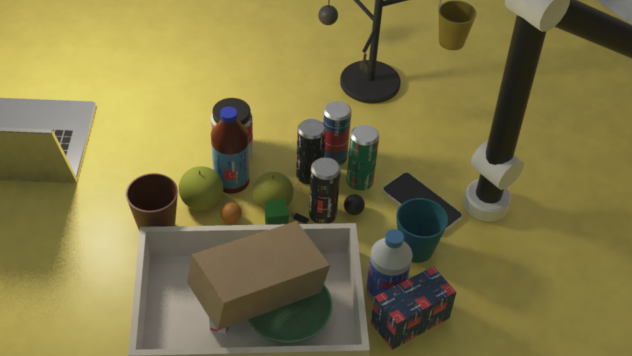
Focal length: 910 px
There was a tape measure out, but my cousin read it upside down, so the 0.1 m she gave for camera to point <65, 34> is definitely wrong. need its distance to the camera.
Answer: 2.05 m
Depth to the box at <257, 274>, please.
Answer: 1.45 m
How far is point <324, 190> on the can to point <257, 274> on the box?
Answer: 0.25 m
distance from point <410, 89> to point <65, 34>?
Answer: 0.78 m
